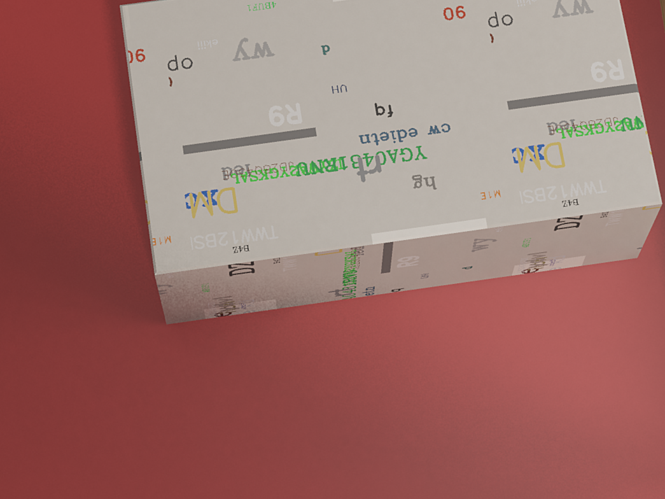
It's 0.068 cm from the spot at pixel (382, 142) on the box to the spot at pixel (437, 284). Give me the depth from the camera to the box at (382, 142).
0.709 m.
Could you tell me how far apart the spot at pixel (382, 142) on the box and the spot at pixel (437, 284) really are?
Roughly 0.068 m. The 0.068 cm figure must have the wrong number or unit.
